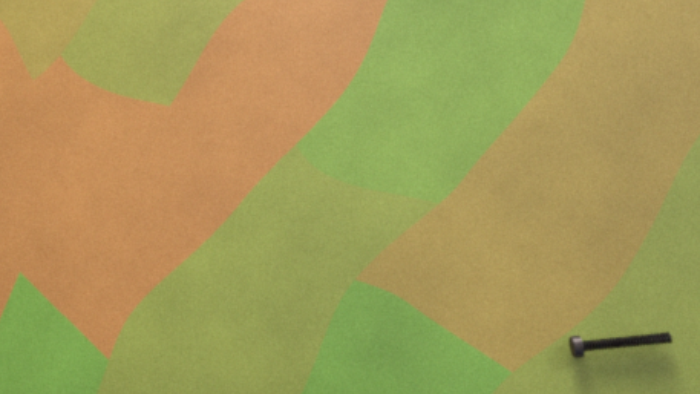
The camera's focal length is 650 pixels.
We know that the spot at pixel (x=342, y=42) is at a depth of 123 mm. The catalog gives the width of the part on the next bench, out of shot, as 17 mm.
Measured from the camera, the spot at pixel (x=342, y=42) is 123 mm away.
